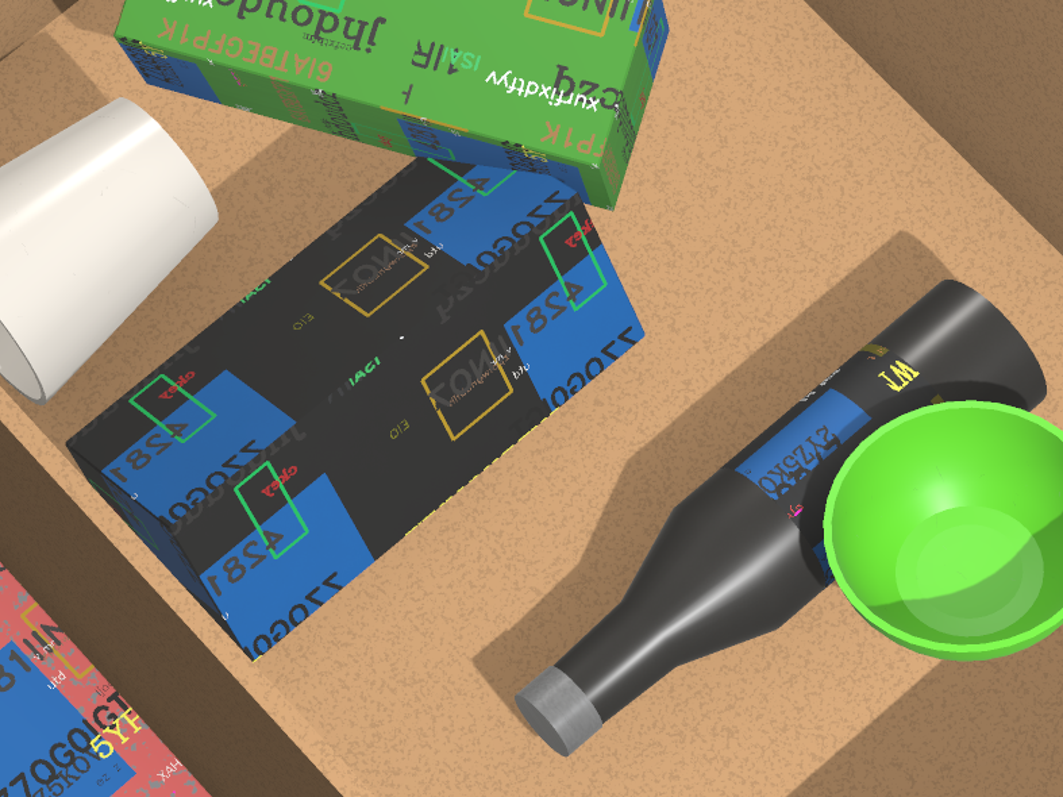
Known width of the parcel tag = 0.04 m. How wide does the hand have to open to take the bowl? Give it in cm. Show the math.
Distance from the camera: about 158.5 cm
Edges: (870, 625), (1062, 433)
Size in the image = sqrt((1062 - 870)^2 + (625 - 433)^2) = 272 px
Focal length: about 4330 px
Real size = distance from the camera * size in the image / focal length = 158.5 * 272 / 4330 = 10.0 cm
